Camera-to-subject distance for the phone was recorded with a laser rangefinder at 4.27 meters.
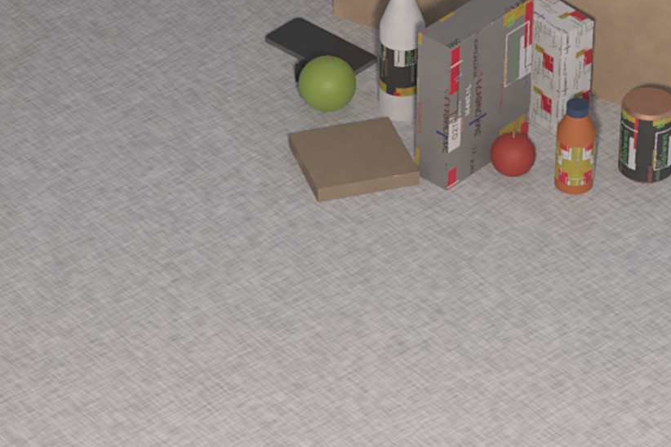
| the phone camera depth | 4.27 meters |
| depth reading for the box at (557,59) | 4.1 meters |
